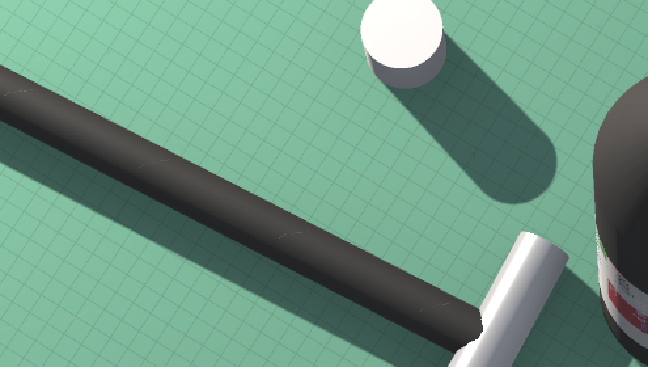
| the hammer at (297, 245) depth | 176 cm. |
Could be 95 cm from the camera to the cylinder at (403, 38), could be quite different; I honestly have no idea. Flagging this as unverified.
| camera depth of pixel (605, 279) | 167 cm. |
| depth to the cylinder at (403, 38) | 177 cm. |
